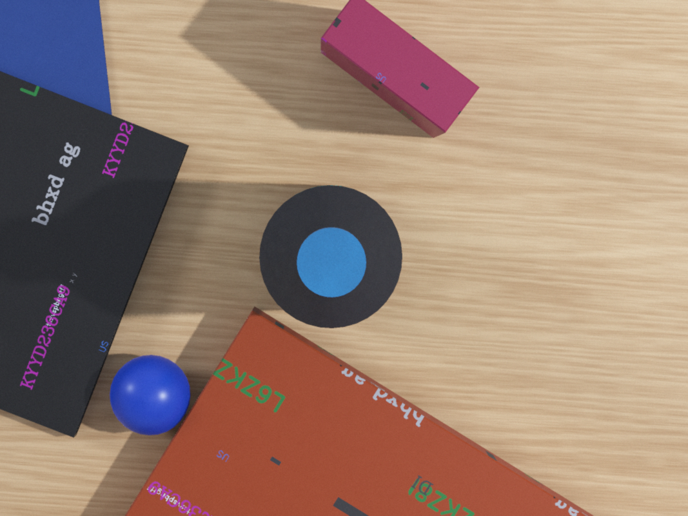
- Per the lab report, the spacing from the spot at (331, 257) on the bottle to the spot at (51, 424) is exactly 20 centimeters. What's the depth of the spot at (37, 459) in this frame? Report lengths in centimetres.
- roughly 72.4 centimeters
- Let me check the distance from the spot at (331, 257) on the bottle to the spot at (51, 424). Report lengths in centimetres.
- 20 centimeters
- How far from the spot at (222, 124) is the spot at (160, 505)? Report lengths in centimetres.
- roughly 16.6 centimeters
